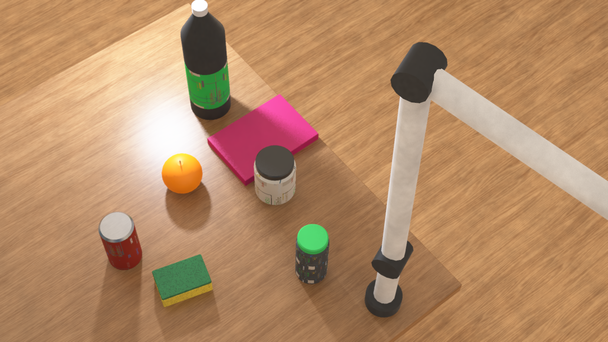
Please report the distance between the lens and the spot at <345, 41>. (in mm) 2999 mm
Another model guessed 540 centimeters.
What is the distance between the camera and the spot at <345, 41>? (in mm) 2999 mm
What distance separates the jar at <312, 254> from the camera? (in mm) 1636 mm
